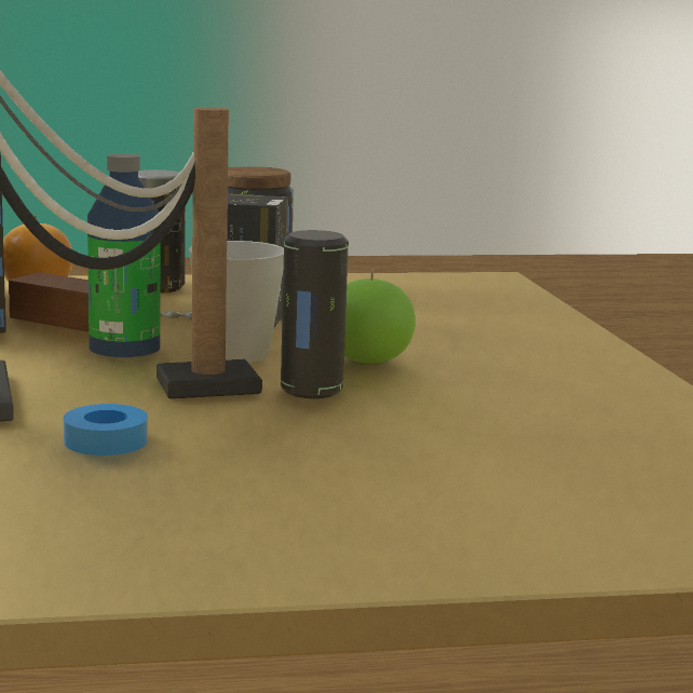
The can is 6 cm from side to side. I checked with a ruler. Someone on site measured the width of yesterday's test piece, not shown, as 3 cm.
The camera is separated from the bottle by 135 cm.
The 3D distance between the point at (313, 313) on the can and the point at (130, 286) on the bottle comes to 23 cm.
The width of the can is 6 cm.
